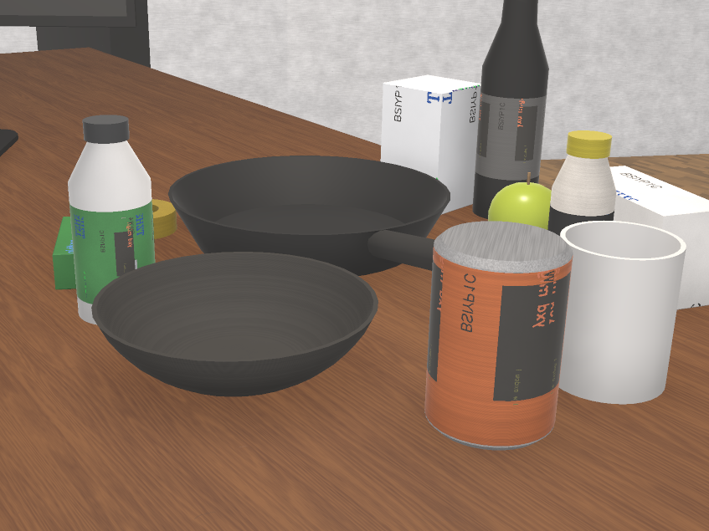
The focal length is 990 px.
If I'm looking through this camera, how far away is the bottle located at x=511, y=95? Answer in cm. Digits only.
88

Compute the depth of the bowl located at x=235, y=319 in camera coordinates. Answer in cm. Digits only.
68

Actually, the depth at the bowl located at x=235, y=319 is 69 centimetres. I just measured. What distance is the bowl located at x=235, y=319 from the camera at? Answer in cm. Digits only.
69

